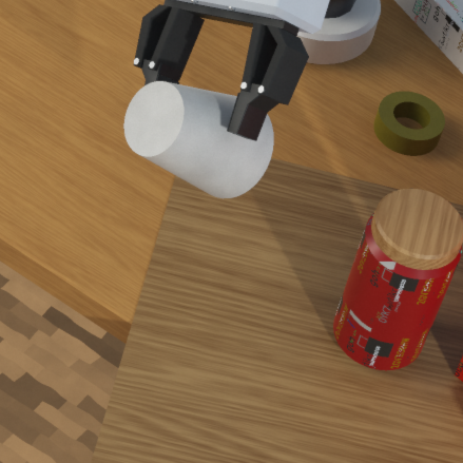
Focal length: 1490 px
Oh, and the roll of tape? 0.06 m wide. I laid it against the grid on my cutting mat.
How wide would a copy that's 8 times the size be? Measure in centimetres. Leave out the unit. 48
